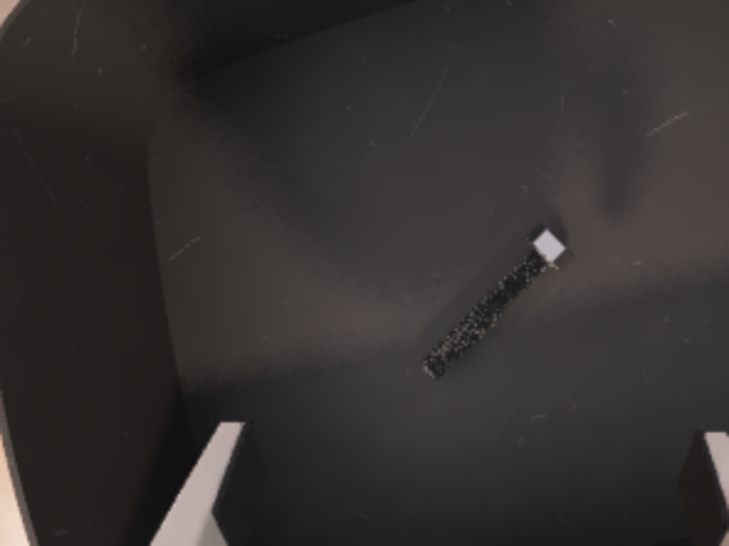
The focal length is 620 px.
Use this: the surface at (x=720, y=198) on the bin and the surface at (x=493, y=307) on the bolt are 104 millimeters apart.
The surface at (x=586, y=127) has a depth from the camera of 240 millimeters.
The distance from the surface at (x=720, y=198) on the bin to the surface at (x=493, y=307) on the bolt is 104 millimeters.
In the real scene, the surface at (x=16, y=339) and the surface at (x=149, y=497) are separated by 91 millimeters, point to point.
